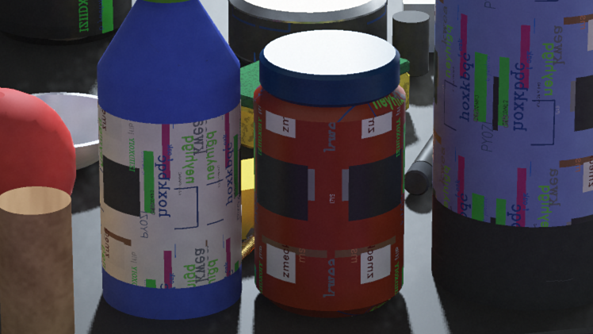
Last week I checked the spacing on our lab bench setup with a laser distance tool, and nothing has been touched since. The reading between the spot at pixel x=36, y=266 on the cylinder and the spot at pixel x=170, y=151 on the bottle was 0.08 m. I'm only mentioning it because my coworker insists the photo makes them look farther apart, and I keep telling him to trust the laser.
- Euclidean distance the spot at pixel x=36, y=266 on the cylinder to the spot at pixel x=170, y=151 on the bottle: 0.08 m
